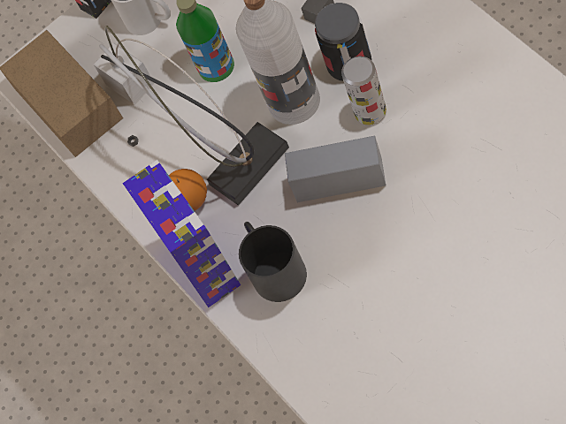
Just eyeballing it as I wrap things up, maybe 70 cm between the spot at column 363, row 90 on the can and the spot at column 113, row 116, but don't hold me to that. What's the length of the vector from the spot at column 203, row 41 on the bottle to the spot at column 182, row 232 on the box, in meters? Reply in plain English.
About 0.39 m, straight-line.
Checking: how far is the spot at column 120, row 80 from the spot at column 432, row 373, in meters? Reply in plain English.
It comes to 0.71 m.
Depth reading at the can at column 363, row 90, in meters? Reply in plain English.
Depth: 2.1 m.
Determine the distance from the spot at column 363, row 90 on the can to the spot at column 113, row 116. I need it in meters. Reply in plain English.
Around 0.45 m.
